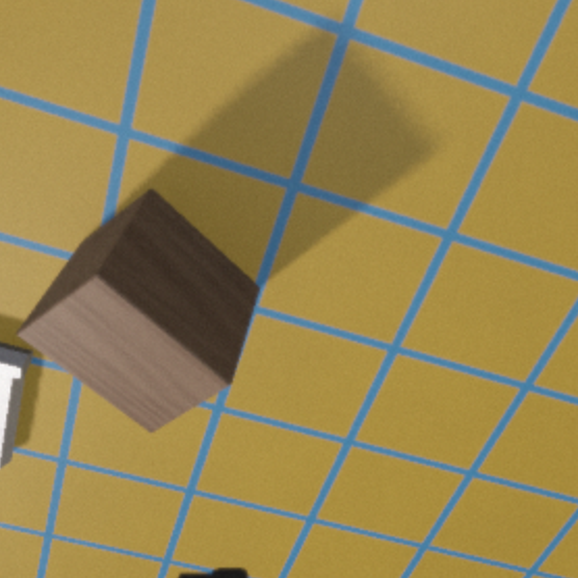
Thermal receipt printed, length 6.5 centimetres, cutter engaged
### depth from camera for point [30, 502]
24.9 centimetres

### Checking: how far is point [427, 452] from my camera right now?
21.3 centimetres

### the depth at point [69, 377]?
21.2 centimetres

